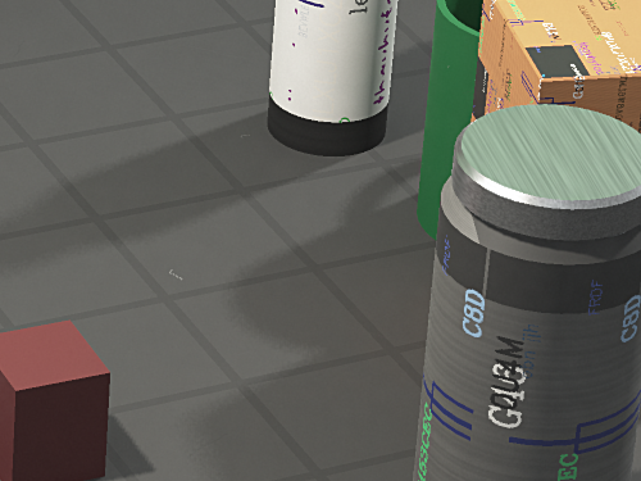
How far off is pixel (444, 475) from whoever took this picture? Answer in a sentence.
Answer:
It's 135 cm away.
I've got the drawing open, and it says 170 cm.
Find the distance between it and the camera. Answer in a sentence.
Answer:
You said it's 170 cm.
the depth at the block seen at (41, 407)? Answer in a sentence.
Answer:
It's 174 cm away.
